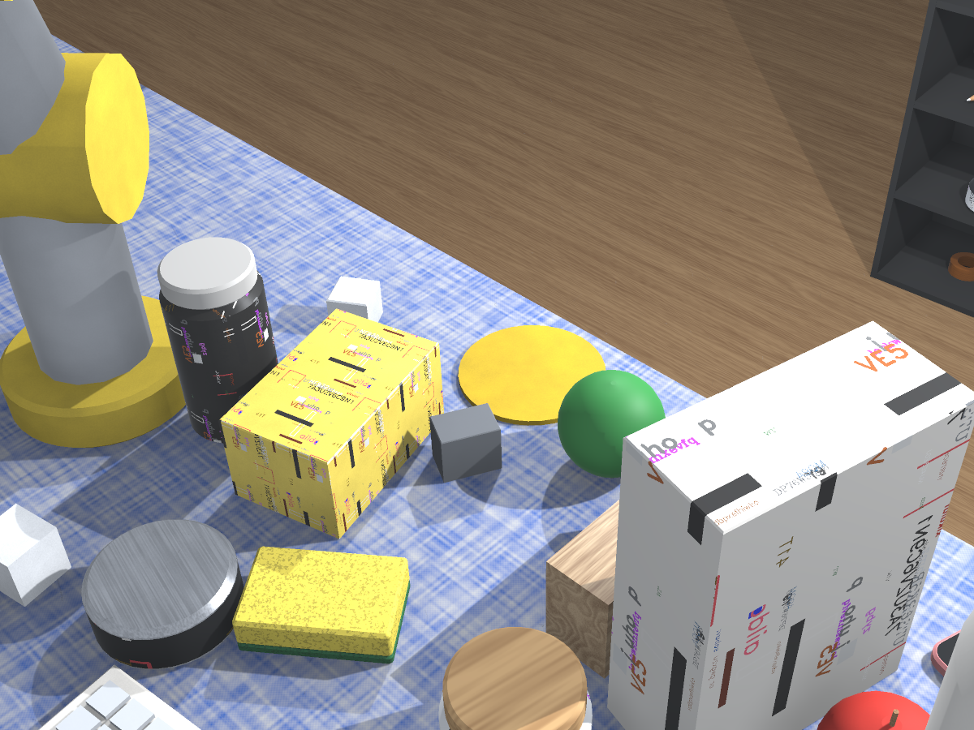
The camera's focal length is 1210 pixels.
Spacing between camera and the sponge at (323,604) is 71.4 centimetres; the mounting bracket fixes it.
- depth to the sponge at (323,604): 71.4 centimetres
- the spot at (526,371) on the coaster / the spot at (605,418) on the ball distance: 13.8 centimetres
